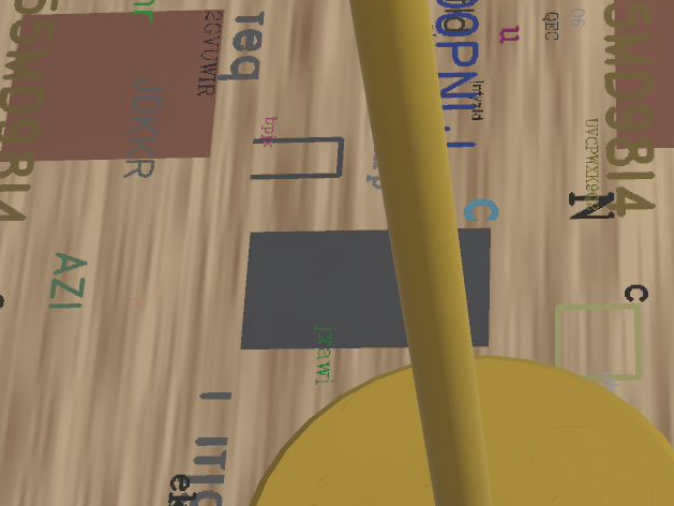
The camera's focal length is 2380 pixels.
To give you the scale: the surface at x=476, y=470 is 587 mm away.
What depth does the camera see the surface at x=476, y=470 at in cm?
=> 58.7 cm
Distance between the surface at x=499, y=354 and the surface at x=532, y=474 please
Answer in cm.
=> Approximately 4.9 cm
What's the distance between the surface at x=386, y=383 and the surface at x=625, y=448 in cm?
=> Approximately 7 cm
